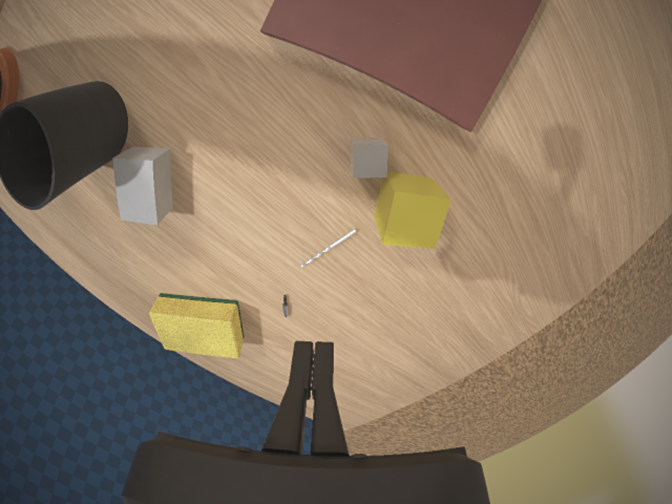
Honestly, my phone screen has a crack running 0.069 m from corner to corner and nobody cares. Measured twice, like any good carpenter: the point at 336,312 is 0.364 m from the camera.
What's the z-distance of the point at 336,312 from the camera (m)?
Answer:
0.364 m.
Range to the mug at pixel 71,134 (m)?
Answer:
0.148 m.
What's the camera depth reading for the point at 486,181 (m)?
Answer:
0.273 m.
